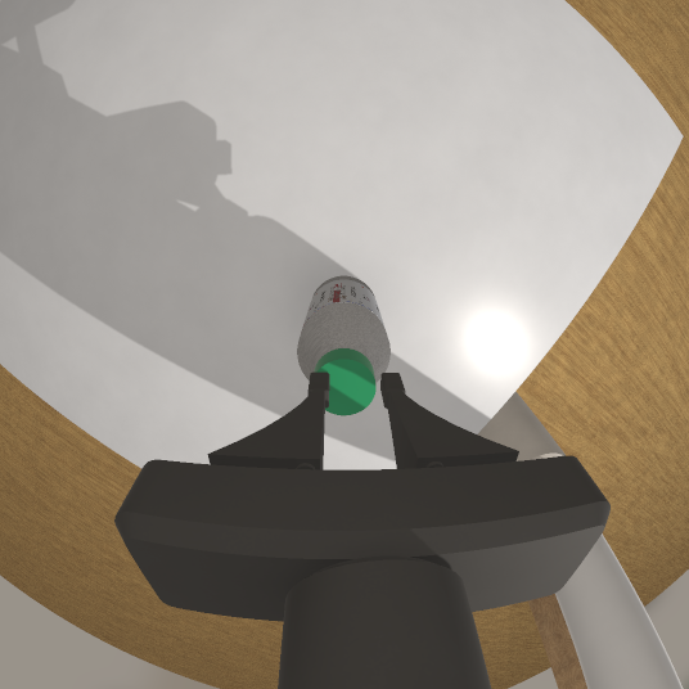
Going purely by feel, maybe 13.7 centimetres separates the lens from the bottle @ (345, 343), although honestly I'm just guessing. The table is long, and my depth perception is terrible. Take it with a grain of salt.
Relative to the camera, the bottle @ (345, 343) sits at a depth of 18.4 centimetres.
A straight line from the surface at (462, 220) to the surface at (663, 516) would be 278.9 centimetres long.
